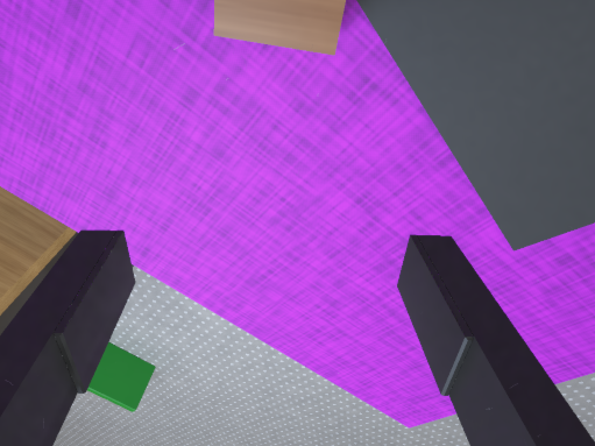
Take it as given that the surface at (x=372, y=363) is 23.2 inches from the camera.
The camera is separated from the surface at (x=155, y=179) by 16.4 inches.
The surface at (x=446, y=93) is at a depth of 12.4 inches.
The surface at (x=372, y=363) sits 23.2 inches from the camera.
